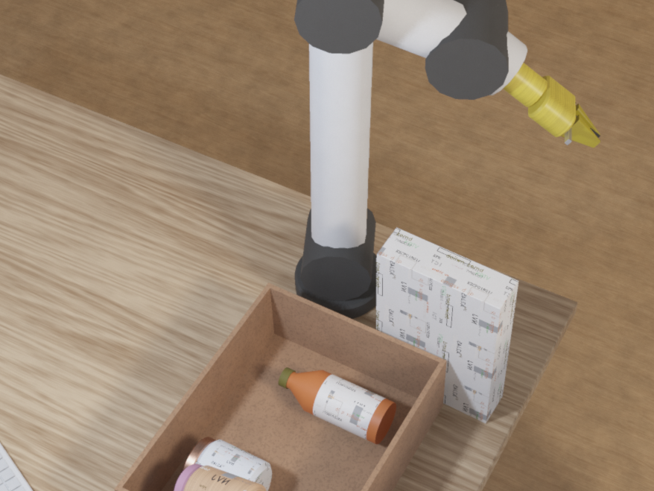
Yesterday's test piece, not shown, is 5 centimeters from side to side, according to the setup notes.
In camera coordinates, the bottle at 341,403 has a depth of 192 centimeters.
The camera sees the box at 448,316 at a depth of 183 centimeters.
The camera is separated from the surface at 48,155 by 235 centimeters.
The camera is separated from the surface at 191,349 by 207 centimeters.
